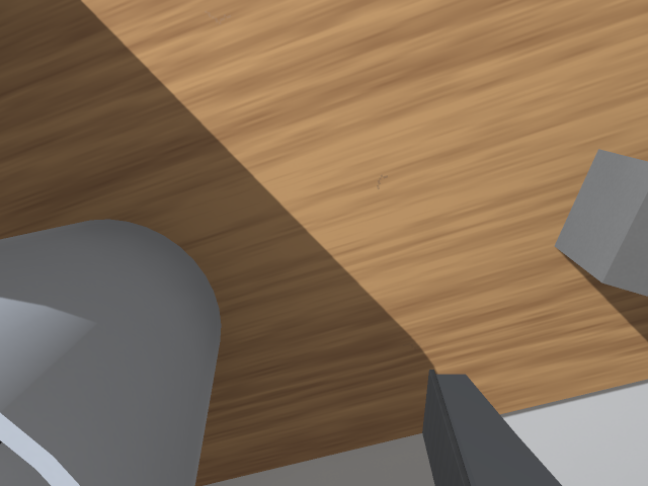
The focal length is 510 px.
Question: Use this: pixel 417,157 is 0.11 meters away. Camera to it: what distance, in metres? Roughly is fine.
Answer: 0.11

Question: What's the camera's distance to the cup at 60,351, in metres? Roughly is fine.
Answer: 0.06

